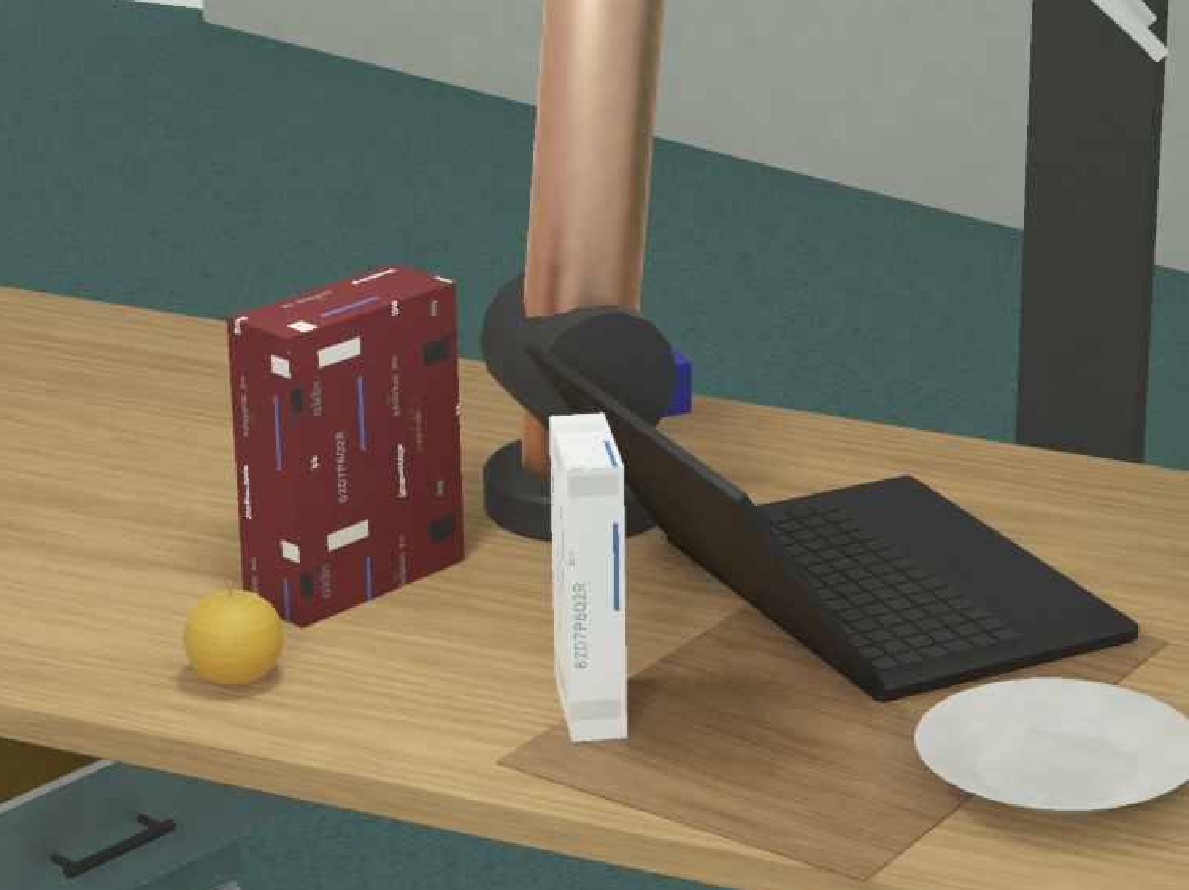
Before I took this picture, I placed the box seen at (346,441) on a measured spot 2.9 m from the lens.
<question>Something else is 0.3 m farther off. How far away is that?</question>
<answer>3.2 m</answer>
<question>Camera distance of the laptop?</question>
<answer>~3.04 m</answer>
